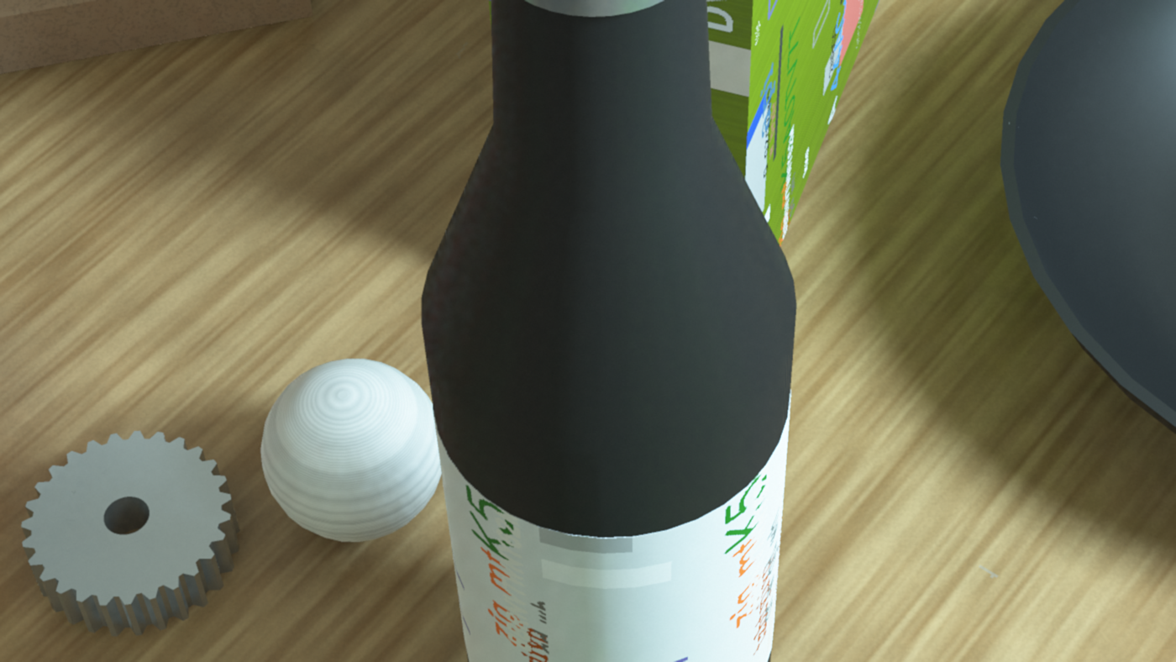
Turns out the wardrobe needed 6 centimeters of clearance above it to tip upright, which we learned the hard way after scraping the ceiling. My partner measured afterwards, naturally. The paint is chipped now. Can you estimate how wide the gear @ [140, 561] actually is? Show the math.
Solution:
Depth: about 47.7 cm
Endpoints: (30, 566), (231, 501)
Apparent span = sqrt((231 - 30)^2 + (566 - 501)^2) = 211 px
Focal length: about 2210 px
Physical span = depth * apparent span / focal length = 47.7 * 211 / 2210 = 4.6 cm
